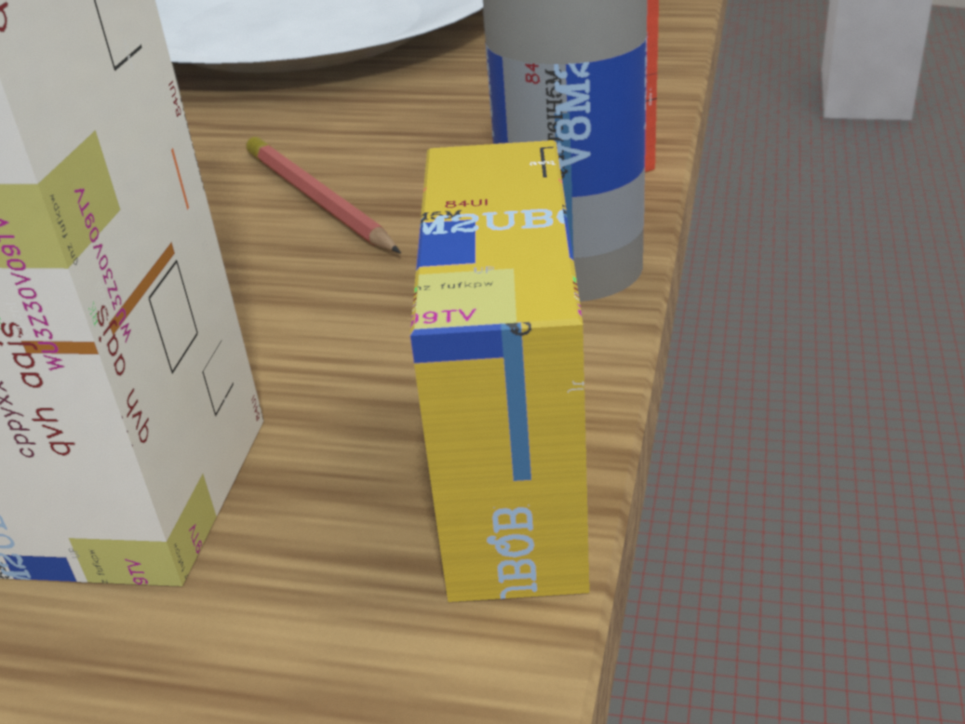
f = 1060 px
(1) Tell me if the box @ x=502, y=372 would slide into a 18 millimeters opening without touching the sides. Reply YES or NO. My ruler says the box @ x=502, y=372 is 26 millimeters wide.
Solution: NO
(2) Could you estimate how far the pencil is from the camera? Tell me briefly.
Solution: The camera is 325 millimeters from the pencil.
